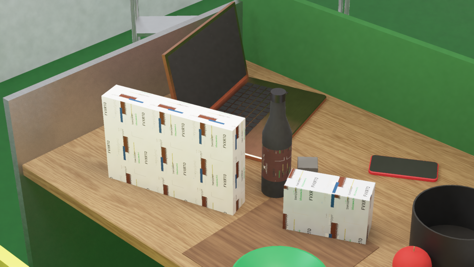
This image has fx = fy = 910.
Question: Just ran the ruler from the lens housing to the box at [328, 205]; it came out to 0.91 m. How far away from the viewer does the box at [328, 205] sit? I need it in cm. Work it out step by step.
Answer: Depth ≈ 91.0 cm (as stated)
There's nothing to calculate: the depth is 91.0 cm.
